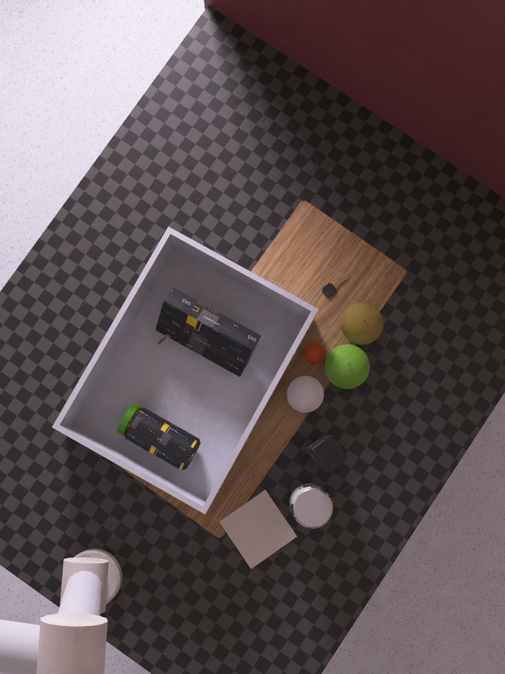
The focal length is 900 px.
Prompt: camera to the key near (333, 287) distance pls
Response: The camera is 1.68 m from the key near (333, 287).

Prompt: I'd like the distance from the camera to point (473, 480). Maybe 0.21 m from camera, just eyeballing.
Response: About 2.45 m.

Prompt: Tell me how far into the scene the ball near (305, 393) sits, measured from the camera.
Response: 1.6 m, roughly.

